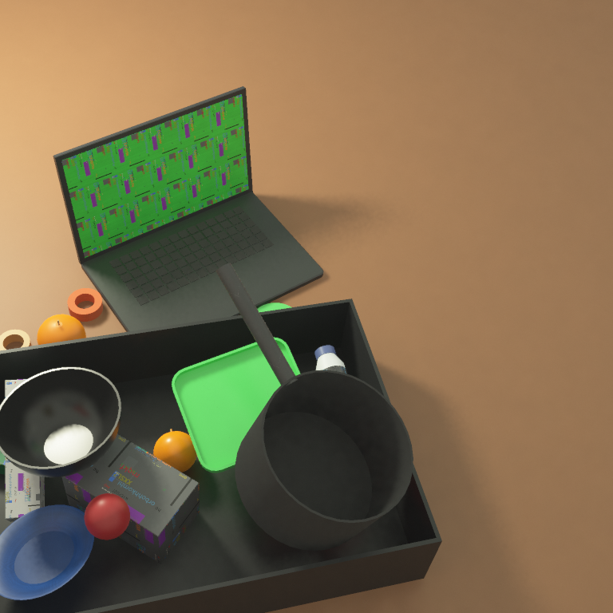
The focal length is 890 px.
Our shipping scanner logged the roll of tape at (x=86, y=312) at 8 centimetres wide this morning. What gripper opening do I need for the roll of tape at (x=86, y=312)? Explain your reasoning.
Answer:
Physical span = 8.0 cm (your figure)
There's nothing to calculate: the width is 8.0 cm.
